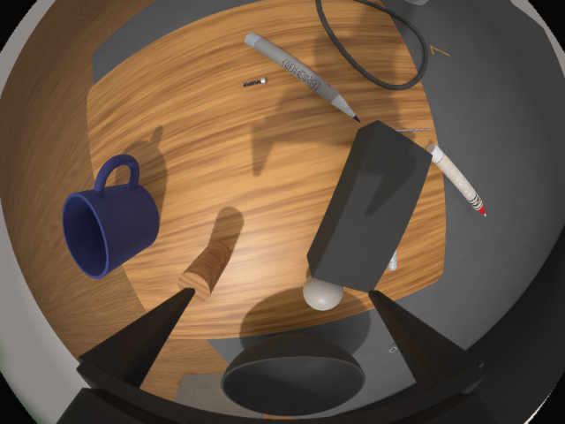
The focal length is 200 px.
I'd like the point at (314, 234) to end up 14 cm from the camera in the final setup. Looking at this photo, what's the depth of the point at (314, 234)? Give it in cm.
about 19 cm
